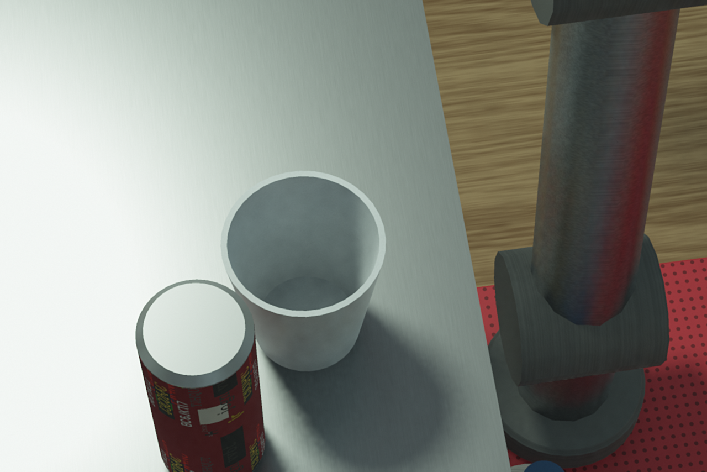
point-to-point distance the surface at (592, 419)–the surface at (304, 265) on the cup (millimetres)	618
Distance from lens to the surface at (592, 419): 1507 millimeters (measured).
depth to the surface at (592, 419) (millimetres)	1507
